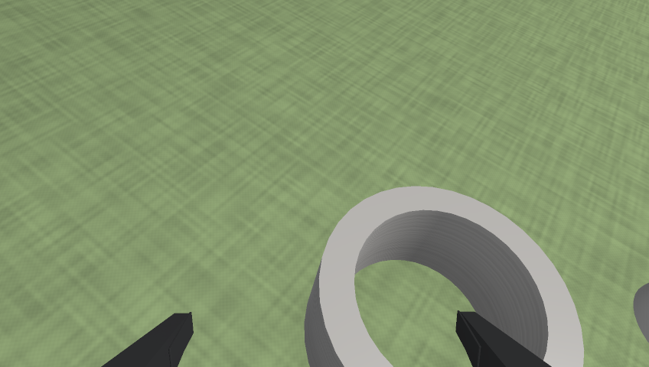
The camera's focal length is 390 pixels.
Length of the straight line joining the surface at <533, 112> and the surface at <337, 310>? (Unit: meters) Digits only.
0.26
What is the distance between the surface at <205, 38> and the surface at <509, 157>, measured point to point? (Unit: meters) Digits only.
0.25
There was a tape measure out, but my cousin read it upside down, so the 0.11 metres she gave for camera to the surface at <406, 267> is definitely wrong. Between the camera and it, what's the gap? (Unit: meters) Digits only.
0.21
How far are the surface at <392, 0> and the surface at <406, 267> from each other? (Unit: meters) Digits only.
0.3
